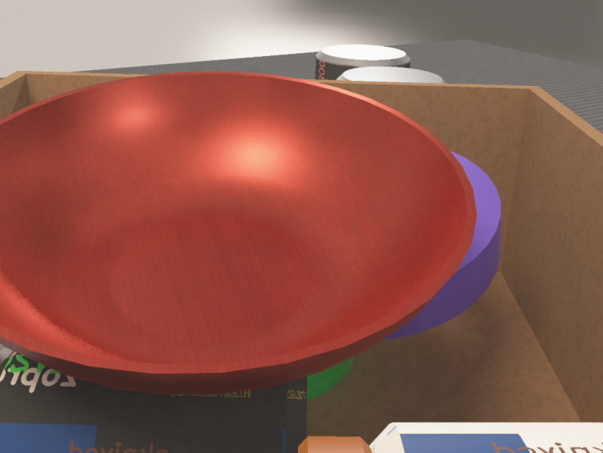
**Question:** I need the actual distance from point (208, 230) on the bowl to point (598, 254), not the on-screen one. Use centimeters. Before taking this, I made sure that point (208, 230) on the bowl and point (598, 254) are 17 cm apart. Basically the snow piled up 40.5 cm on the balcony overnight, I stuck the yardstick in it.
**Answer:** 17 cm.

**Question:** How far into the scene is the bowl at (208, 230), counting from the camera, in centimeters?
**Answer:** 28.3 cm.

